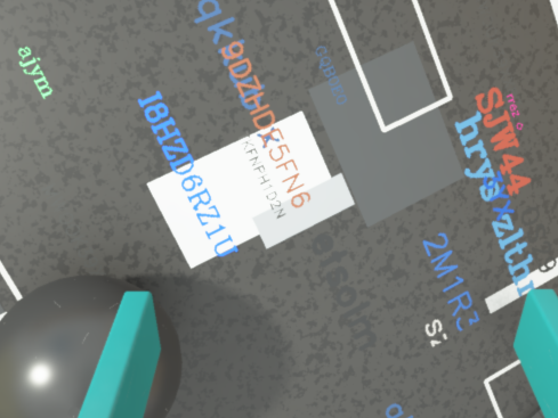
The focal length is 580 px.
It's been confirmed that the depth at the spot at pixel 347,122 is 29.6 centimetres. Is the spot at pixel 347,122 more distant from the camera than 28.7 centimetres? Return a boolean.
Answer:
true
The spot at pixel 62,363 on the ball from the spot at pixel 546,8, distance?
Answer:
about 29.3 centimetres
